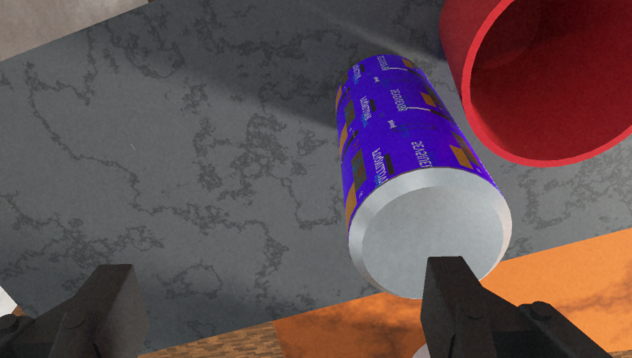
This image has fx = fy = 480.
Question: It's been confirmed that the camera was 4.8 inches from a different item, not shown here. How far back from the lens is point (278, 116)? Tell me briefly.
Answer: Depth: 10.8 inches.

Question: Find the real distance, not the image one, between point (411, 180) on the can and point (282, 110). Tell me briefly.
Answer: Roughly 5.7 inches in a straight line.

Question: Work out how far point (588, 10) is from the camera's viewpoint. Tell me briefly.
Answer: It's 8 inches away.

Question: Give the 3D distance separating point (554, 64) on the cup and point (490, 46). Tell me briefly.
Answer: Straight line: 1.4 inches.

